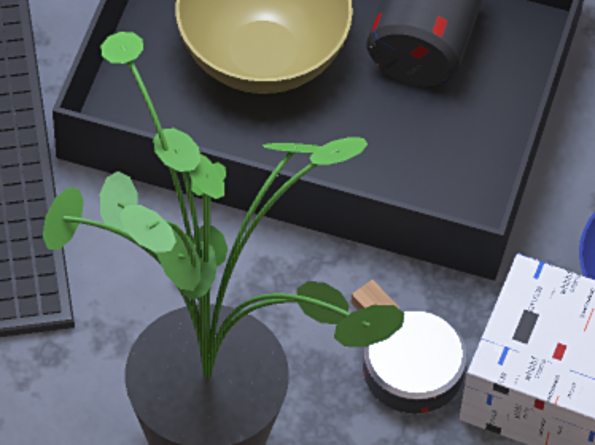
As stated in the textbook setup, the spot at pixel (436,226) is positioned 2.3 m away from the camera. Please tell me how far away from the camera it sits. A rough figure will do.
2.3 m
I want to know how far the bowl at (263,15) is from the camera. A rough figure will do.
2.5 m
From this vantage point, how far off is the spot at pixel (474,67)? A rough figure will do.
2.5 m
